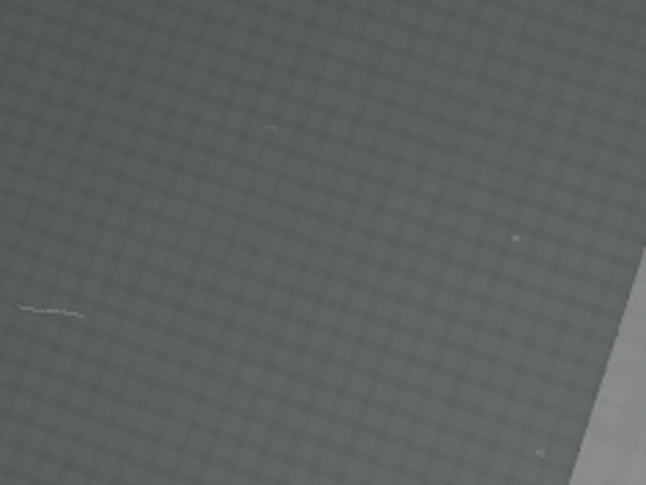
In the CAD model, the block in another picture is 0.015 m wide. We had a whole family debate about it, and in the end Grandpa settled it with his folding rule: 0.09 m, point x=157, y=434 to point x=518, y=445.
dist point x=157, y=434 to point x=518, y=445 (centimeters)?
In the real scene, point x=157, y=434 and point x=518, y=445 are separated by 9 centimetres, point to point.
